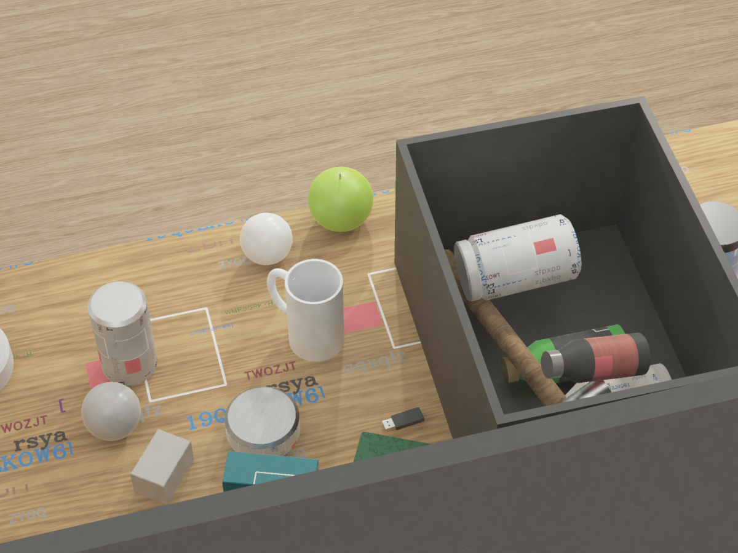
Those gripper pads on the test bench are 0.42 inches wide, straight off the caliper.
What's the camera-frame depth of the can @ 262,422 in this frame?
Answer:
Approximately 67.4 inches.
